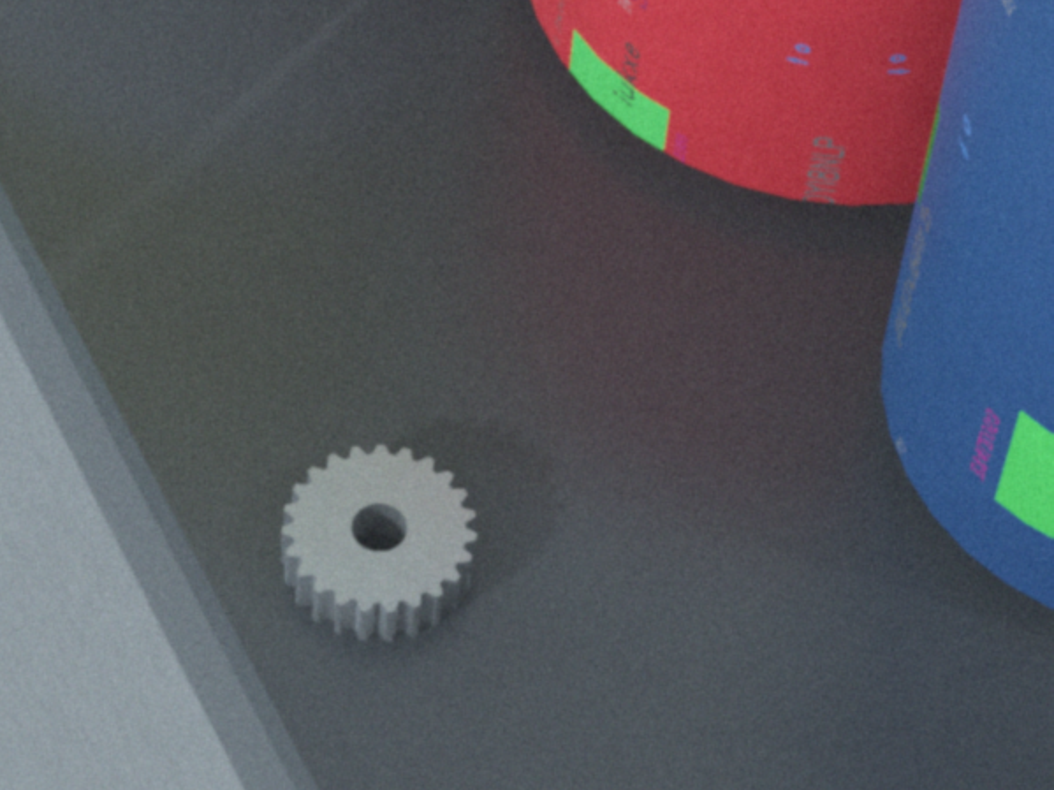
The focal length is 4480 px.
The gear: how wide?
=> 24 mm
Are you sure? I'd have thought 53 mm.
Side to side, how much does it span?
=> 24 mm
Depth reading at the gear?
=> 551 mm
